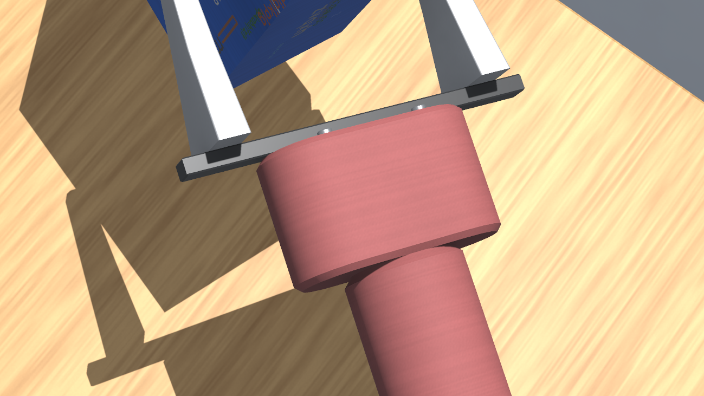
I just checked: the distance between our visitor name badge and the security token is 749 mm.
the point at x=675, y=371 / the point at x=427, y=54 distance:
166 mm
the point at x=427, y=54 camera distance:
697 mm
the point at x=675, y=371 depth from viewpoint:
663 mm
